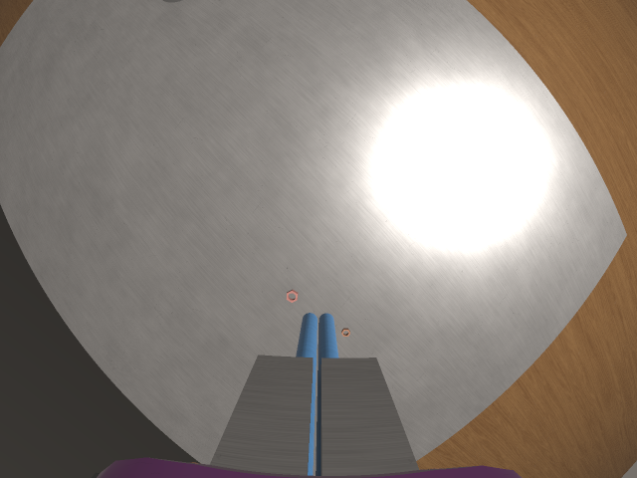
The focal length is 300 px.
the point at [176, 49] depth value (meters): 0.33
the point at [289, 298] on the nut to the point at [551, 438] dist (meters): 2.34
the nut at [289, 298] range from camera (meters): 0.35
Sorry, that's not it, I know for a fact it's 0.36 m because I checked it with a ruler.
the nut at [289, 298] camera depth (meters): 0.36
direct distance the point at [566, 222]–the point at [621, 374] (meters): 2.44
